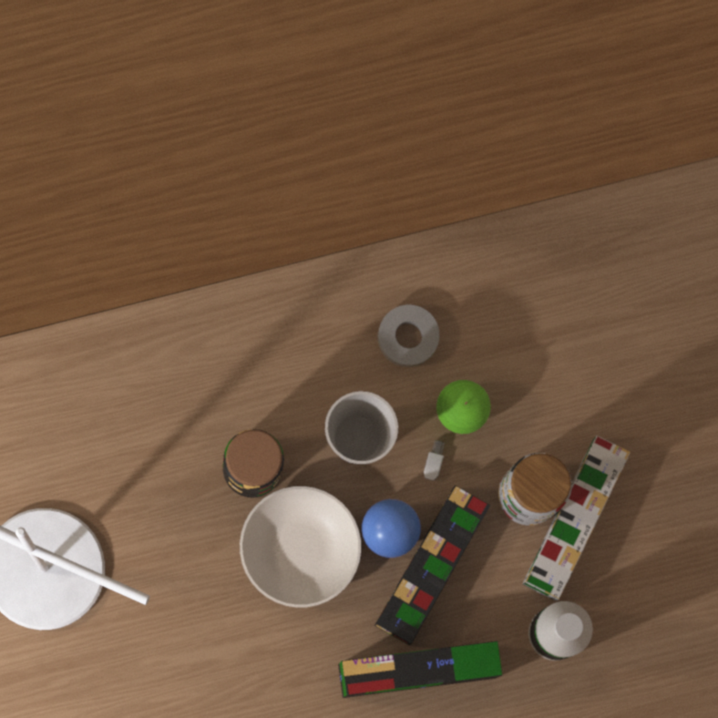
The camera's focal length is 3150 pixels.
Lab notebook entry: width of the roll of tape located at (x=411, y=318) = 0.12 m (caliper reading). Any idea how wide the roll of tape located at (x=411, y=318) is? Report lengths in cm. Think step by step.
Real size = 12.0 cm (given)
Answer: 12.0 cm
